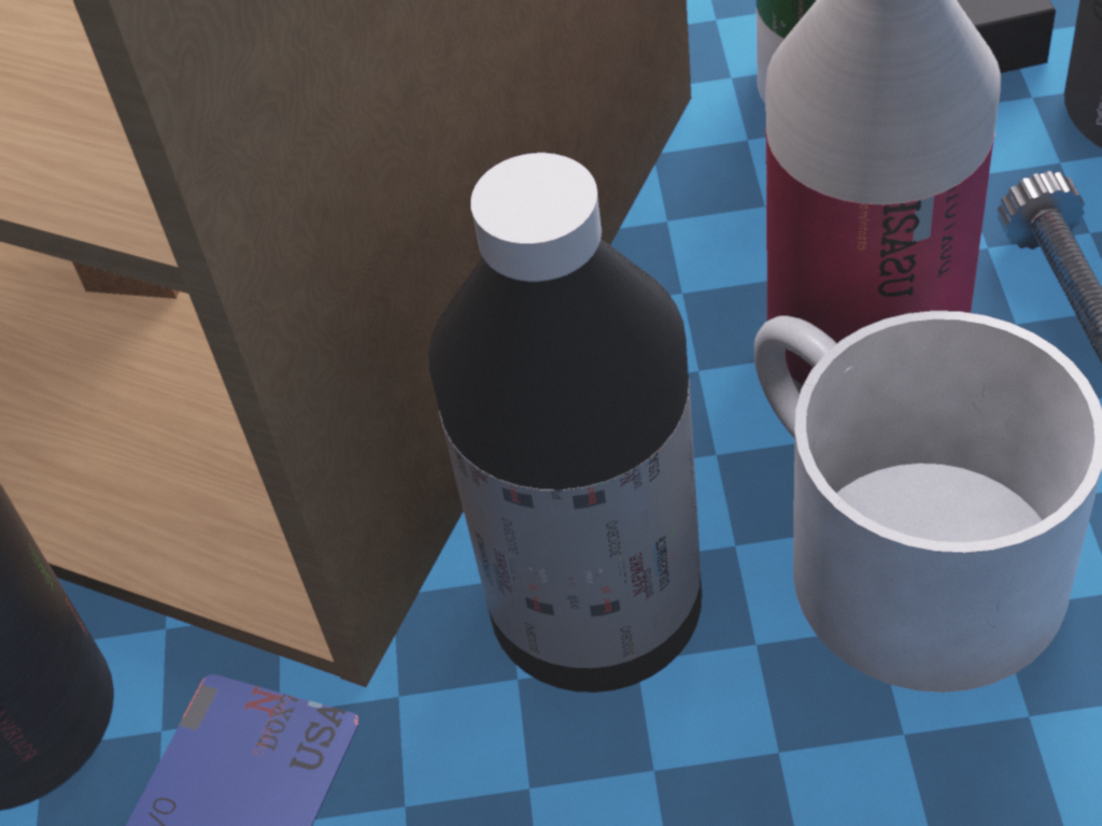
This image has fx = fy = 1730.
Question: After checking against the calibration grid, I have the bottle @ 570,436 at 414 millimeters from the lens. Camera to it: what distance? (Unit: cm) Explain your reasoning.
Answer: Distance from the camera = 41.4 cm (given)
There's nothing to calculate: the depth is 41.4 cm.
